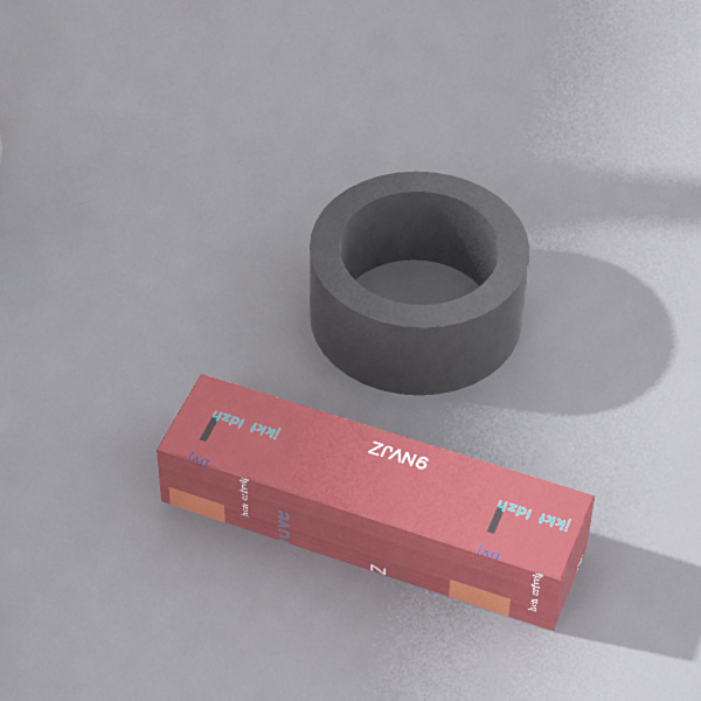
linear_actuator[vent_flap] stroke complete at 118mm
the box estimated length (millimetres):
190
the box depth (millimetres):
896
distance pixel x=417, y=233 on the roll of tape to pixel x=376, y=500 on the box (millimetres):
186
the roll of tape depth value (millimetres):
1032
